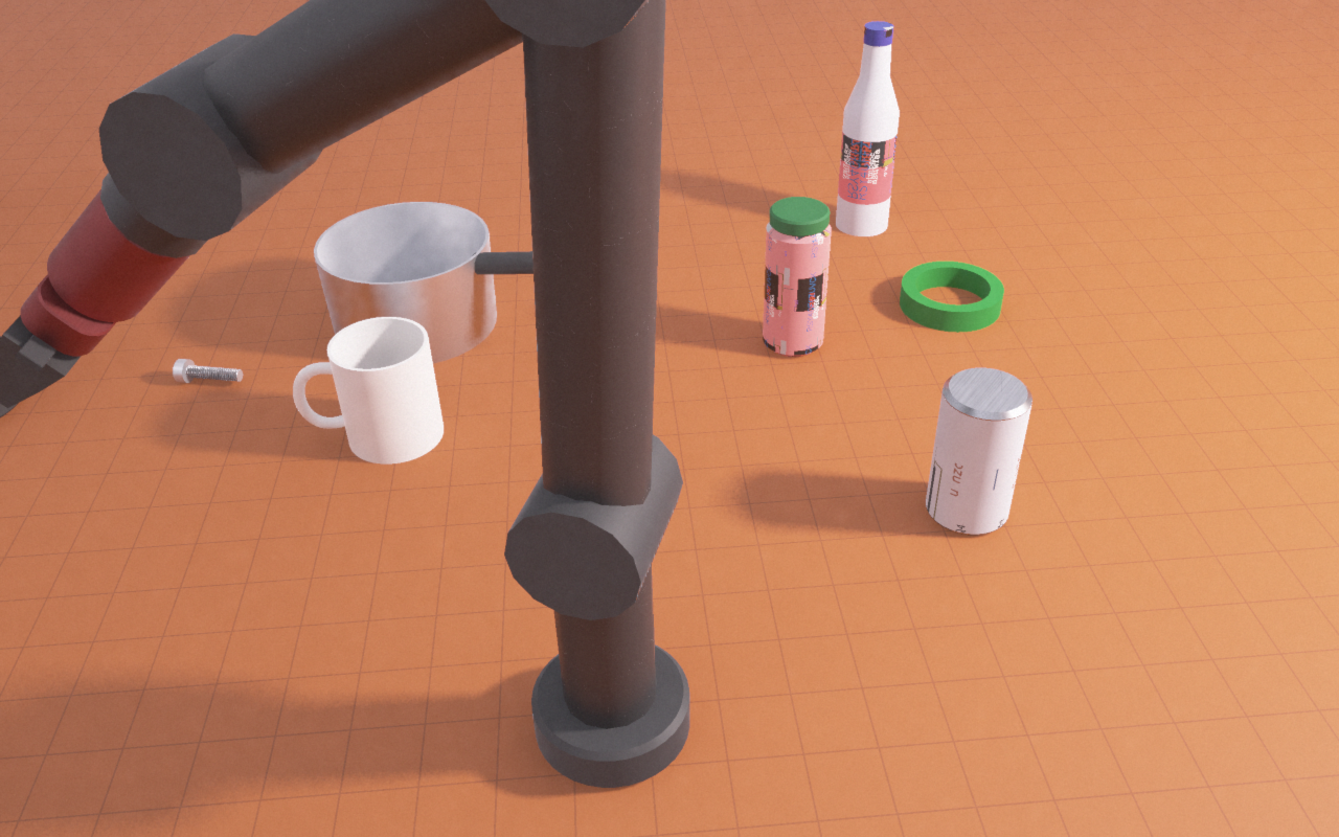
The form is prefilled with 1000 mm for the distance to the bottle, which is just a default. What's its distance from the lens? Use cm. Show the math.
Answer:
Real size ≈ 5.8 cm
Edge pixels: (843, 126), (896, 131)
Apparent size = sqrt((896 - 843)^2 + (131 - 126)^2) = 53 px
Focal length ≈ 1150 px
Depth = focal length * real size / apparent size = 1150 * 5.8 / 53 = 125.8 cm
